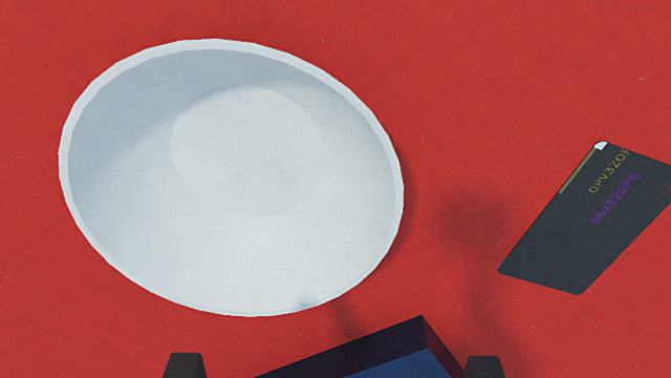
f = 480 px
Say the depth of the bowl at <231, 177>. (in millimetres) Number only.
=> 214
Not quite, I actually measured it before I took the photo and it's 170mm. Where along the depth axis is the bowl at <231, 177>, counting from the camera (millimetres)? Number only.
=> 170
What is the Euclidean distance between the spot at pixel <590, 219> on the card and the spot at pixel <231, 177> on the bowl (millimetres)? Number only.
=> 138
